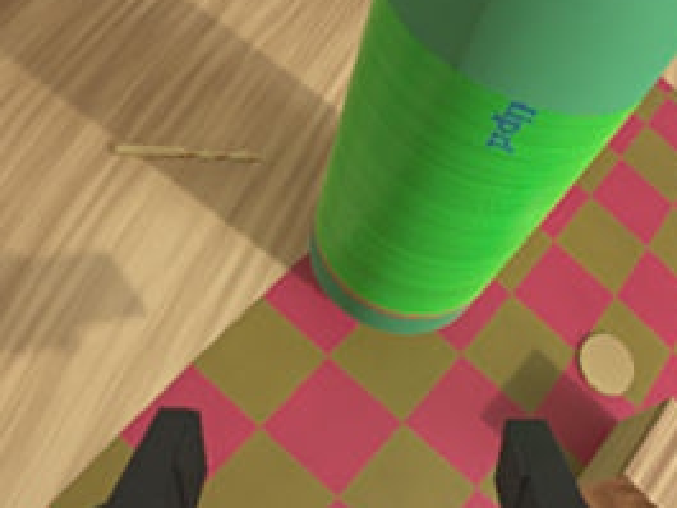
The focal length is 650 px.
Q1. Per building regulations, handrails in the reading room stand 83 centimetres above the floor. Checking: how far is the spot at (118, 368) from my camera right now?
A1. about 20.7 centimetres

